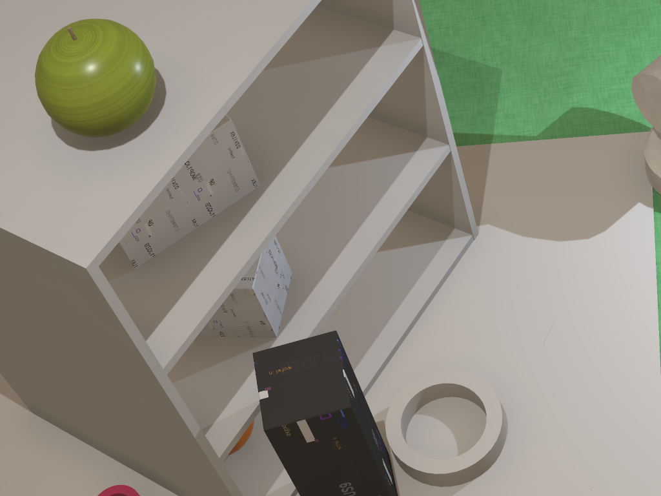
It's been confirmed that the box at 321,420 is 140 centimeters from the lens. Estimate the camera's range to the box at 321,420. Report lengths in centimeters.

140cm

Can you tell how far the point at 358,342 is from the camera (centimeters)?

176.5cm

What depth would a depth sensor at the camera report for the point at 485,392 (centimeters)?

165cm

